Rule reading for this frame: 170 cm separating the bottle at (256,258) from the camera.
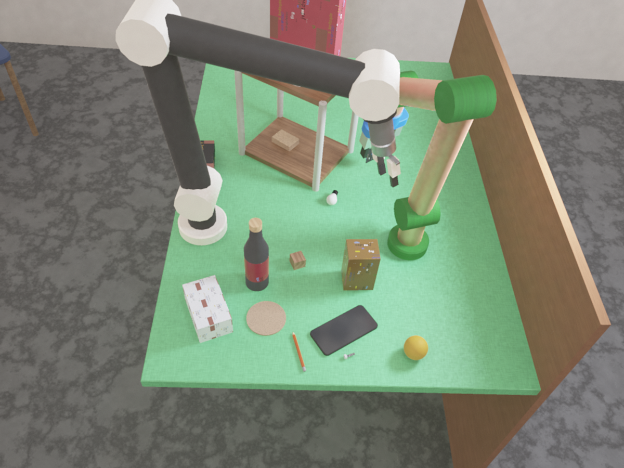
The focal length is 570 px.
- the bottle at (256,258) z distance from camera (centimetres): 170
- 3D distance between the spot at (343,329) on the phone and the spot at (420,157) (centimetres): 88
